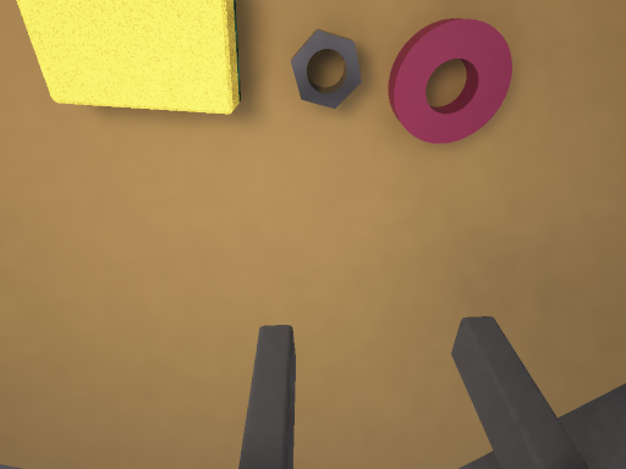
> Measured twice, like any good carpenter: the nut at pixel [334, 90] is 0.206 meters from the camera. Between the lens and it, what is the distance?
0.206 meters
